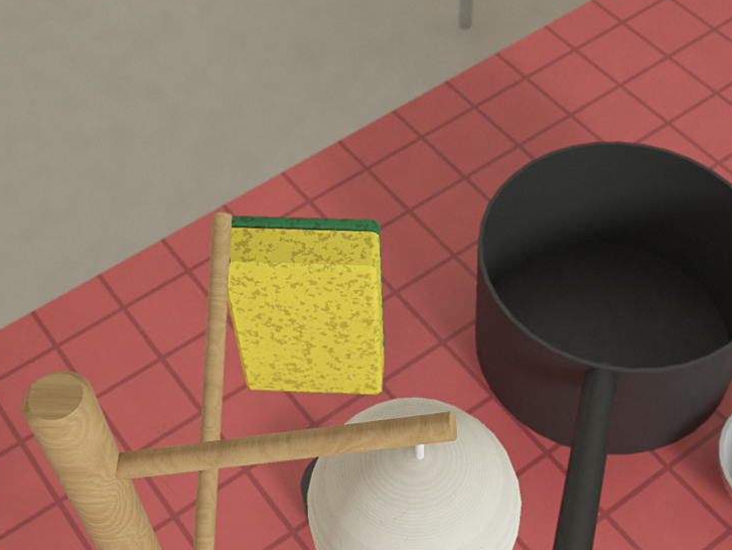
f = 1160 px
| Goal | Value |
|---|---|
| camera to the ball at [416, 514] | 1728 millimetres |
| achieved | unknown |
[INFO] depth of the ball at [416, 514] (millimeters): 281
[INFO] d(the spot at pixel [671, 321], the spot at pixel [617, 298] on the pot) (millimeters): 44
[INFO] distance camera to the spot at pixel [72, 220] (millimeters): 2122
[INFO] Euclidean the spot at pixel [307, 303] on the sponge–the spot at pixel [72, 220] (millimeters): 1693
